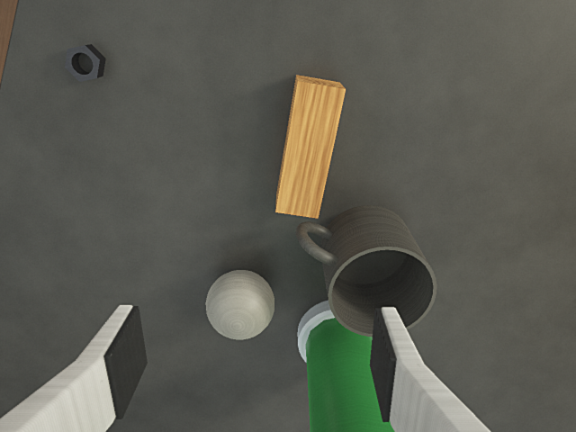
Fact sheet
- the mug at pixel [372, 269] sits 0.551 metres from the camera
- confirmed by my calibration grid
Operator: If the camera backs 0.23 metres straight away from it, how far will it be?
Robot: It works out to 0.781 metres.
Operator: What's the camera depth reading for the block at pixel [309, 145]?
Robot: Depth: 0.439 metres.
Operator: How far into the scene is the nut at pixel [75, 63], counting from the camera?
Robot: 0.441 metres.
